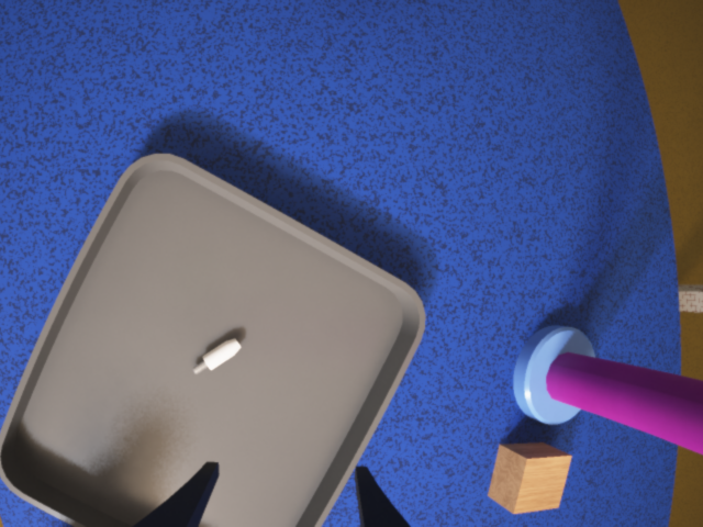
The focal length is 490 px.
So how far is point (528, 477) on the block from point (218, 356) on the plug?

27.2 centimetres

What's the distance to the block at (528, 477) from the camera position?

36.4 centimetres

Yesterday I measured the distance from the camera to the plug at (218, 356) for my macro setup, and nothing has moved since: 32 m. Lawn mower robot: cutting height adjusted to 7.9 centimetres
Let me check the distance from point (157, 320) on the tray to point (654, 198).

51.7 centimetres

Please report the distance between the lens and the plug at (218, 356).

That 32 m doesn't fit this picture. I'd estimate 32 centimetres.

